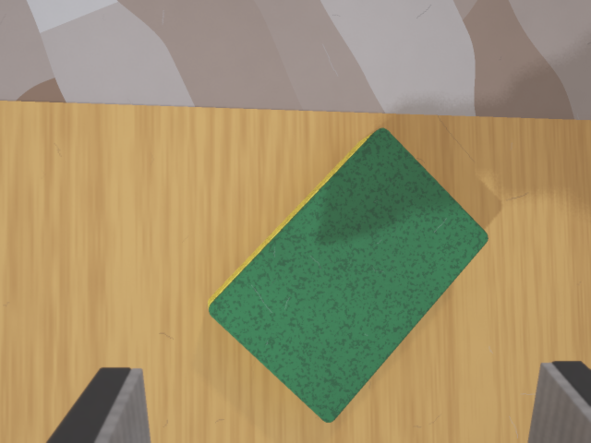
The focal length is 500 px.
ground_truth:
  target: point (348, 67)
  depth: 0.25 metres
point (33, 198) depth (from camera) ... 0.22 metres
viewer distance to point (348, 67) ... 0.25 metres
